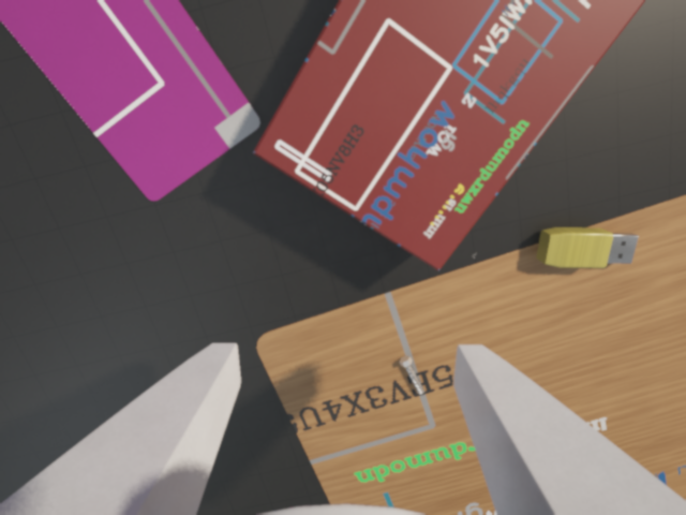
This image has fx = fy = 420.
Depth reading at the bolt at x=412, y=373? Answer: Somewhere near 18.8 cm.
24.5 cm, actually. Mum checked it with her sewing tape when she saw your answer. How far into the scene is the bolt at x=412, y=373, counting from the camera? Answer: That's given as 24.5 cm.
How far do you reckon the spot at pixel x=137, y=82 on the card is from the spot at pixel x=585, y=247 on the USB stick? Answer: 23.4 cm
